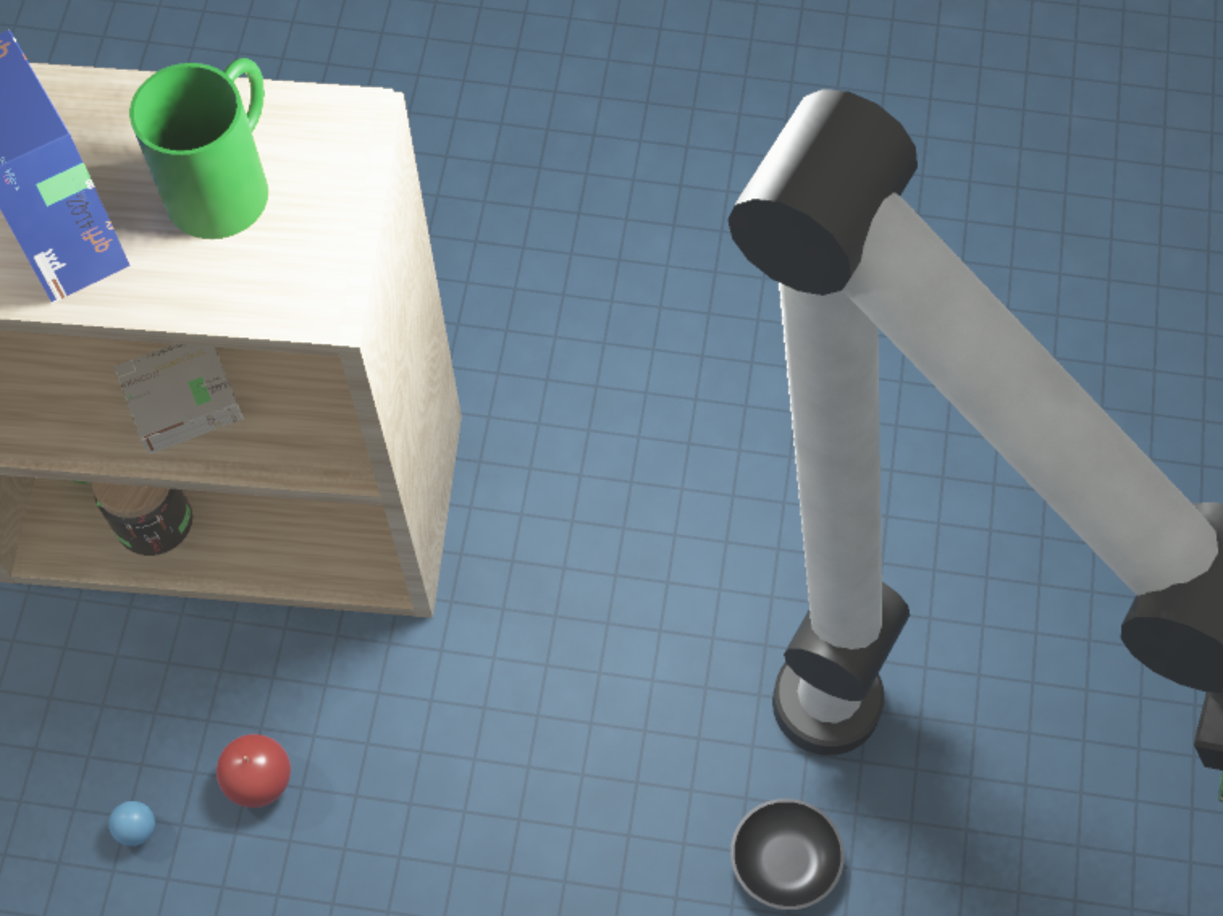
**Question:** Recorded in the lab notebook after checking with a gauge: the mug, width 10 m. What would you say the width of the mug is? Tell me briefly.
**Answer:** It looks closer to 0.08 m, so I'd double-check that 10 m.

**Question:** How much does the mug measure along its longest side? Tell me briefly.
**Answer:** Around 0.12 m long.

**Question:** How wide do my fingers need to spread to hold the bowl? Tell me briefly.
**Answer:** I'd say 0.1 m.

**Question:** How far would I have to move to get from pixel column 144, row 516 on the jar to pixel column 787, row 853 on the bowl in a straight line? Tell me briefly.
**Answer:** Looks like 0.66 m.

